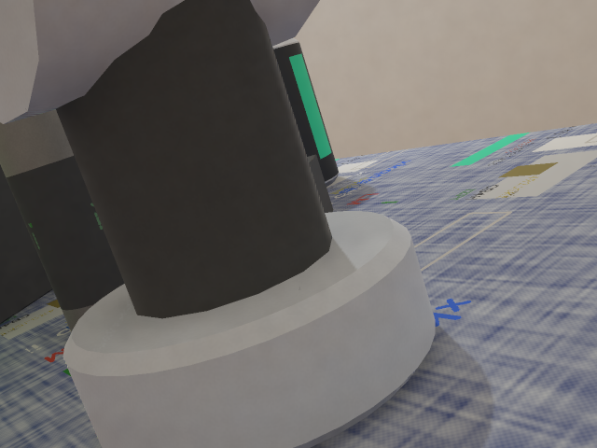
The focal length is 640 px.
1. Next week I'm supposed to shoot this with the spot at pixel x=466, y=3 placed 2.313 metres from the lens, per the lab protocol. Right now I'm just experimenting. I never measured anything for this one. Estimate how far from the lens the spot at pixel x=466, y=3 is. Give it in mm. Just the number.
2586
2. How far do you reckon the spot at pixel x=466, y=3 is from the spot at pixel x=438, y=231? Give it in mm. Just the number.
2540
